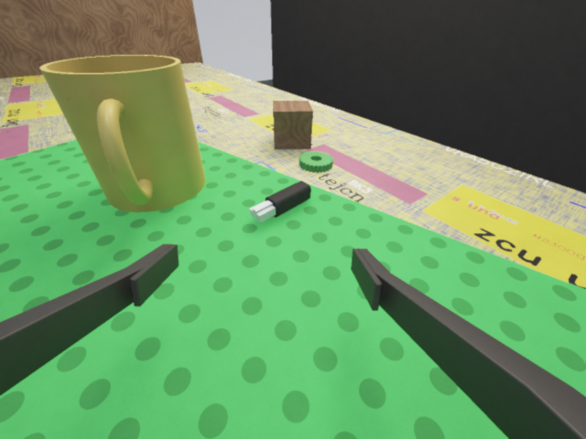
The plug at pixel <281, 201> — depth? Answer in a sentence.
The distance between the lens and the plug at pixel <281, 201> is 7.6 inches.
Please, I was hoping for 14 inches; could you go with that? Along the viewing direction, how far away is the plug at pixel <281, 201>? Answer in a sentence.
In camera coordinates, the plug at pixel <281, 201> has a depth of 7.6 inches.
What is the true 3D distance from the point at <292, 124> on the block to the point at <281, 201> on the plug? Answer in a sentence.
The straight-line distance between the point at <292, 124> on the block and the point at <281, 201> on the plug is 5 inches.
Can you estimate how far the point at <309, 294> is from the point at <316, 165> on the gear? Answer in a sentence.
Measured point to point, the point at <316, 165> on the gear and the point at <309, 294> are 5.7 inches apart.
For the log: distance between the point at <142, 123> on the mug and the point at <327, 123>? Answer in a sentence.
The vector from the point at <142, 123> on the mug to the point at <327, 123> has a length of 10.3 inches.
